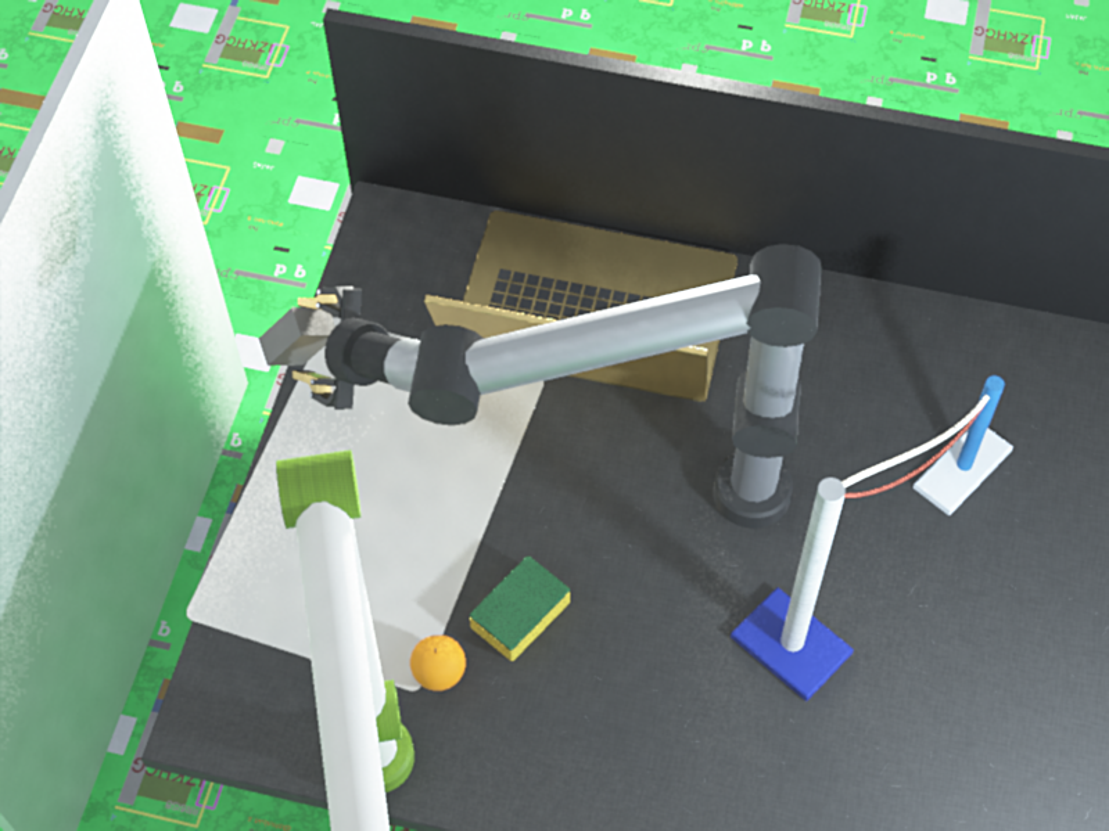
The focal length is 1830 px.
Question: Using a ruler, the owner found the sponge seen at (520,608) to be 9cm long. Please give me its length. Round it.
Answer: 9cm.

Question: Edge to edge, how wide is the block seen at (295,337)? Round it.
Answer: About 5cm.

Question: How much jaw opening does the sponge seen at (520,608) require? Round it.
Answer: About 6cm.

